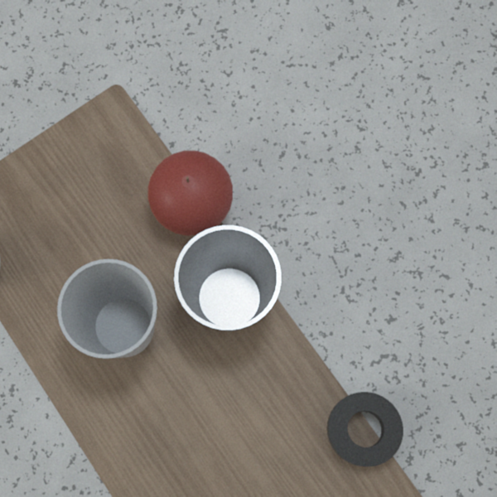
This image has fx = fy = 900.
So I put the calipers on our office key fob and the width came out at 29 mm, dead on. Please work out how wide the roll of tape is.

66 mm

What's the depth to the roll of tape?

799 mm

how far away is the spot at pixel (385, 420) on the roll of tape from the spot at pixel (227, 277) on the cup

193 mm

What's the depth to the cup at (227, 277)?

856 mm

